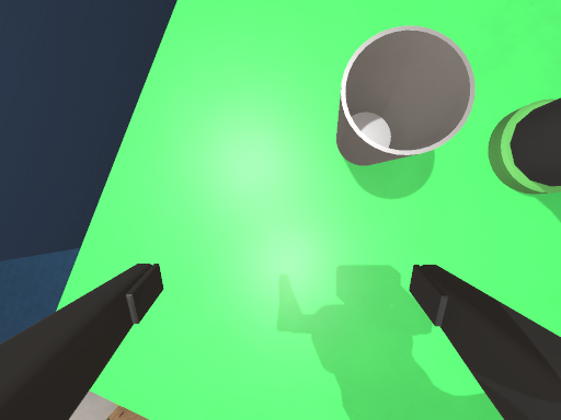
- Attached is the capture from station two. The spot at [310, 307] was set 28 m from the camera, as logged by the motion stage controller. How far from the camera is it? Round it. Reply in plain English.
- It looks closer to 28 centimetres, so I'd double-check that 28 m.
